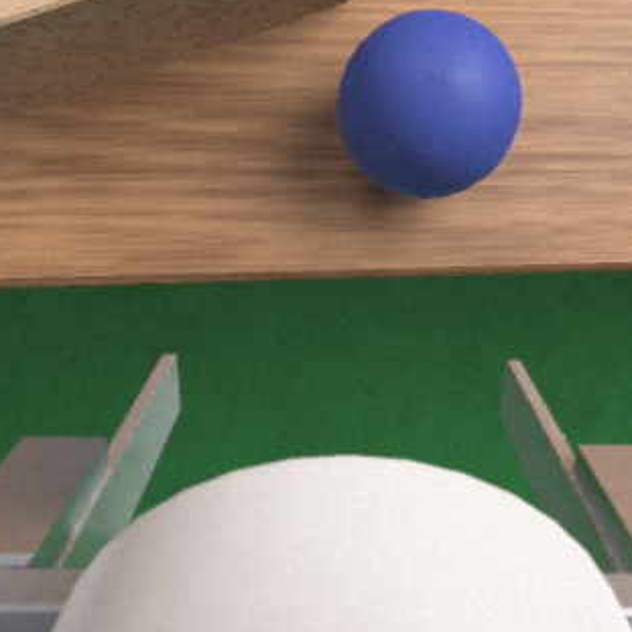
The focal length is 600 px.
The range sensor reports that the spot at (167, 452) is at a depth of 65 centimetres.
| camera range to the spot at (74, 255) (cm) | 12.7 |
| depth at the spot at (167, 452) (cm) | 65 |
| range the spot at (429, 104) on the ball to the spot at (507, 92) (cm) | 1.5 |
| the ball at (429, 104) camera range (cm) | 9.4 |
